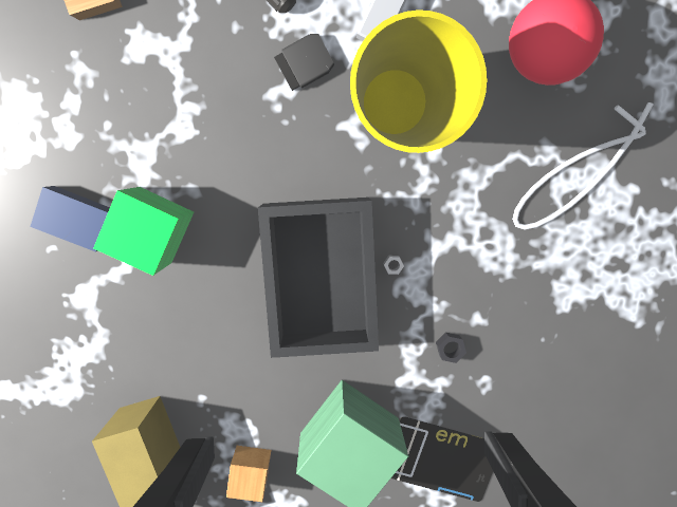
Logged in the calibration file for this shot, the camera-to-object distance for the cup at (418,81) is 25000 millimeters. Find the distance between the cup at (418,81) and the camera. It looks closer to 369 millimeters, so I'd double-check that 25000 millimeters.
